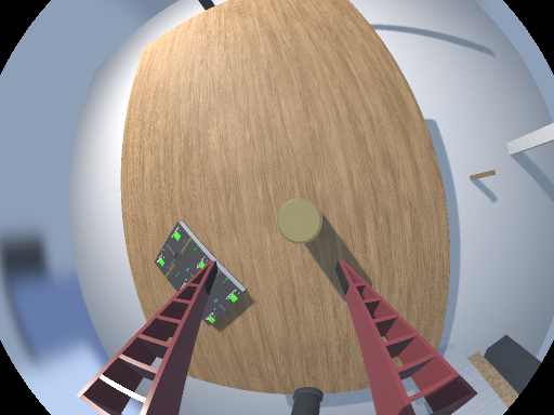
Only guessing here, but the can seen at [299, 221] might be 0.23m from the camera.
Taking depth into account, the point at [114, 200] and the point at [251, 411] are 2.97m apart.
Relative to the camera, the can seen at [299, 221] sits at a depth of 0.27m.
